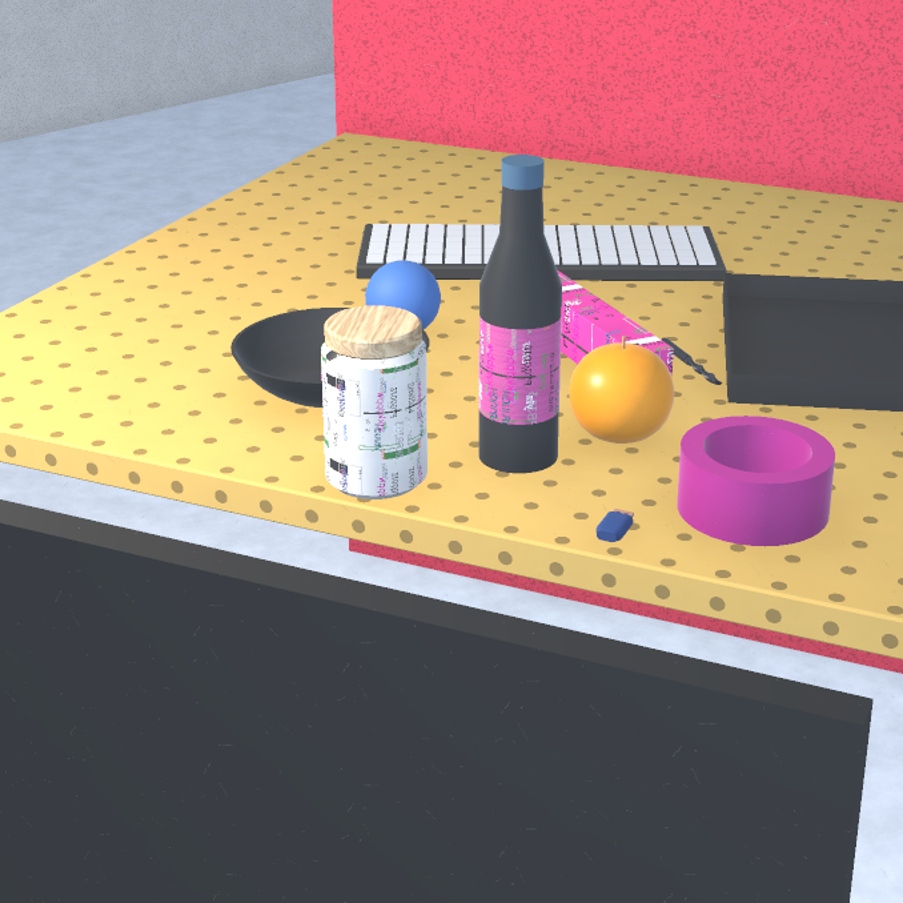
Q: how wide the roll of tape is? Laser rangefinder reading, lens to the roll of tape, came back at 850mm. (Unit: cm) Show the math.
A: Distance ≈ 85.0 cm (from the question)
Endpoints: (679, 474), (832, 488)
Span in the image = √((832 - 679)² + (488 - 474)²) = 154 px
Focal length ≈ 1650 px
True span = distance × span in the image / focal length = 85.0 × 154 / 1650 = 7.9 cm
